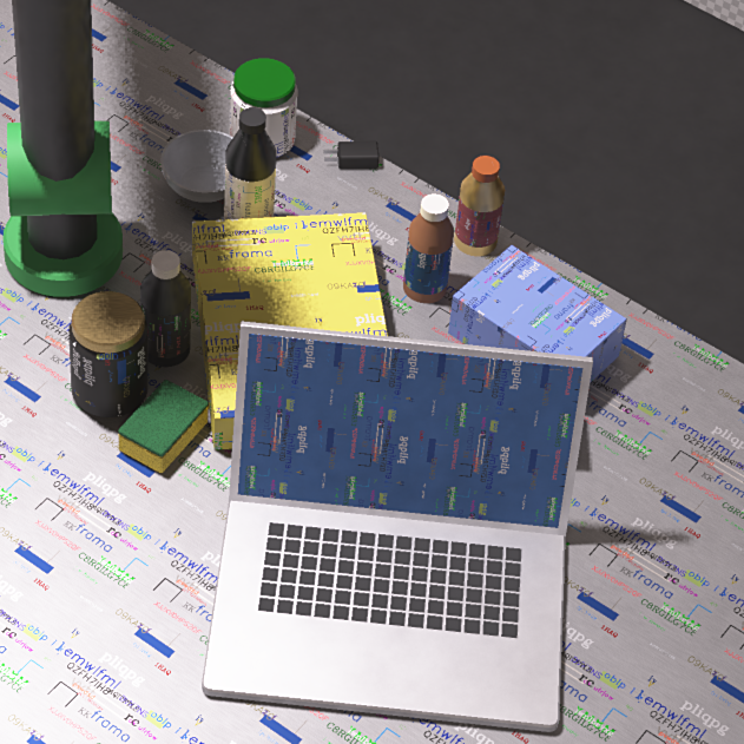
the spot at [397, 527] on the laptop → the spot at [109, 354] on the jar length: 0.35 meters
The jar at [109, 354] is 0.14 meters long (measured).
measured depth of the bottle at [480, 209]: 2.83 meters
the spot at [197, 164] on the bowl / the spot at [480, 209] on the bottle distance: 0.36 meters
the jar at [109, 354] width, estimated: 0.08 meters
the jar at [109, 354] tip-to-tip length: 0.14 meters
